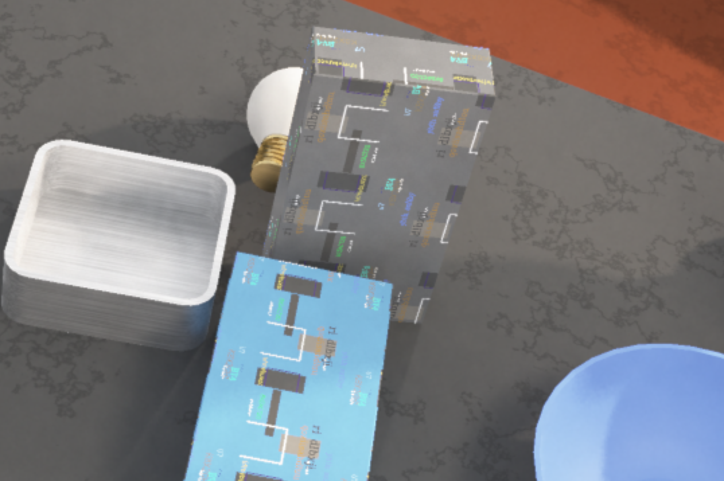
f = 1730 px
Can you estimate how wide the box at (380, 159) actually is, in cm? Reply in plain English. The box at (380, 159) measures 9.9 centimeters across.
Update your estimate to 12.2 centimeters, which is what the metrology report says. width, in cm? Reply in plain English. The width of the box at (380, 159) is 12.2 centimeters.
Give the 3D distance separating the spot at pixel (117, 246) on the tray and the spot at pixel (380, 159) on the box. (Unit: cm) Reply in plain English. Straight-line distance, the spot at pixel (117, 246) on the tray to the spot at pixel (380, 159) on the box: 22.4 centimeters.
